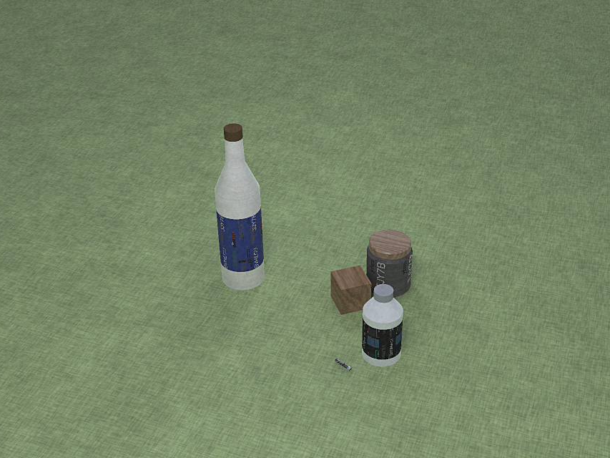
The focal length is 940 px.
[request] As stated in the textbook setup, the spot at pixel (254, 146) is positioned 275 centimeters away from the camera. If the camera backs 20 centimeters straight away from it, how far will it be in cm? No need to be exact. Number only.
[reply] 295
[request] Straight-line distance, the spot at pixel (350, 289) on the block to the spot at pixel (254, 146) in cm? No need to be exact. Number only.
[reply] 81
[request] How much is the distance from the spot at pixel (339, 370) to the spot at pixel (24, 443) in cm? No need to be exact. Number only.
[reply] 64
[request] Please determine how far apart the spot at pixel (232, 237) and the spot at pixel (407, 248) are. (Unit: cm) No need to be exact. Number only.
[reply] 39
